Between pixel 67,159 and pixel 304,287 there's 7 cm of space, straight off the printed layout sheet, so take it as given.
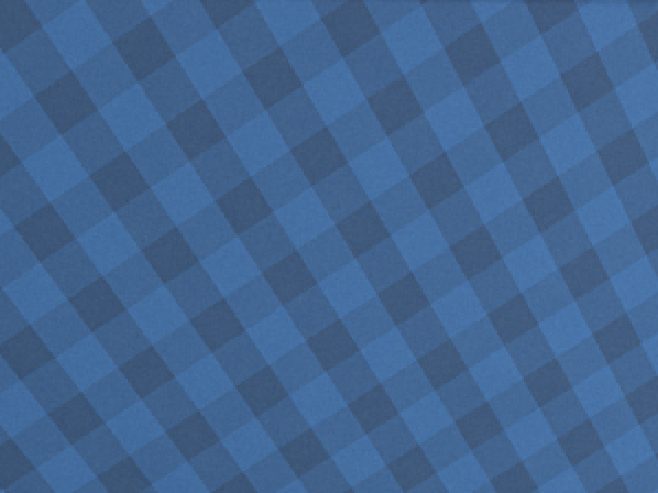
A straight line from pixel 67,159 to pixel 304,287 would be 7 cm long.
